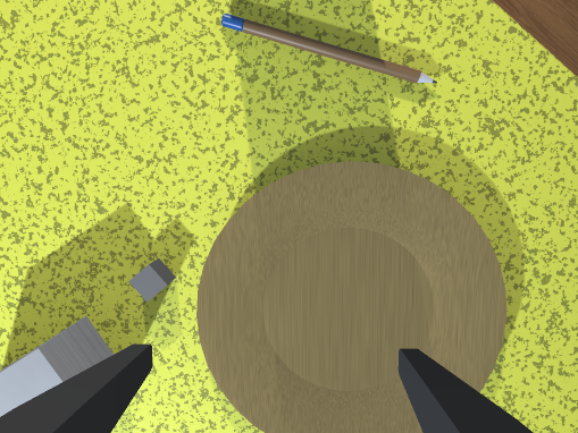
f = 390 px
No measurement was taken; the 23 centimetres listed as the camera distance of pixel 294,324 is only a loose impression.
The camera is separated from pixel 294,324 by 28 centimetres.
